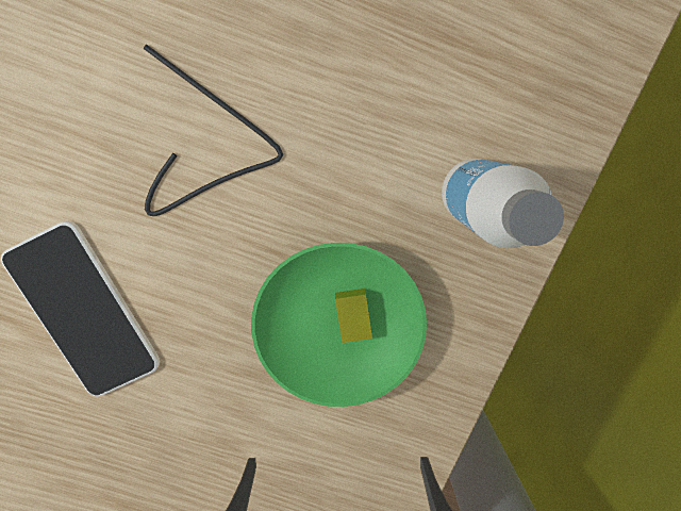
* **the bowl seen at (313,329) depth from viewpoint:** 425 mm
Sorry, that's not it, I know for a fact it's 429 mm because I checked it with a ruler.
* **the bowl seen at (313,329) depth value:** 429 mm
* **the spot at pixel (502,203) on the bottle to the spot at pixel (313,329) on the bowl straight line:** 202 mm
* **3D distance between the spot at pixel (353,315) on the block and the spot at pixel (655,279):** 652 mm
